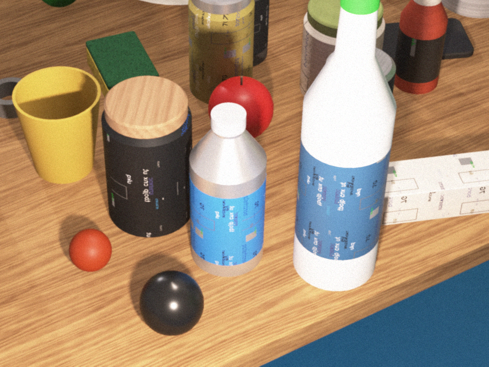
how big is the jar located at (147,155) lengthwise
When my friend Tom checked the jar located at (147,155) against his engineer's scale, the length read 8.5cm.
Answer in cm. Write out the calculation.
Real size: about 8.5 cm (as stated)
So the length is 8.5 cm.
